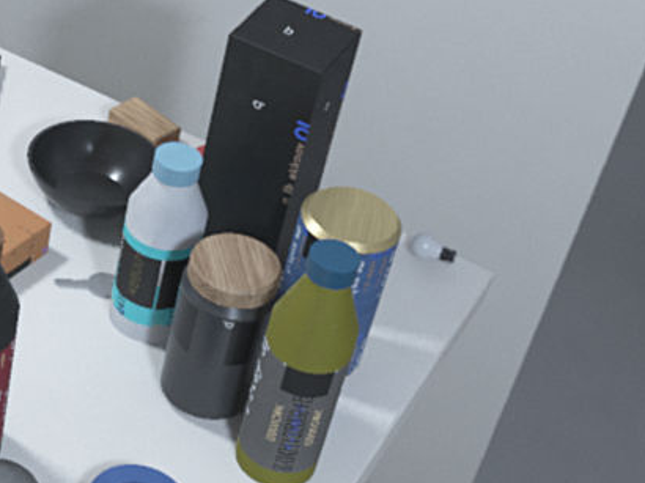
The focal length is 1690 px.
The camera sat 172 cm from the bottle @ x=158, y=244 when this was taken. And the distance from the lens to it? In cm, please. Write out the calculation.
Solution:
Depth ≈ 172.0 cm (your figure)
No estimate is needed, so the answer is 172.0 cm.
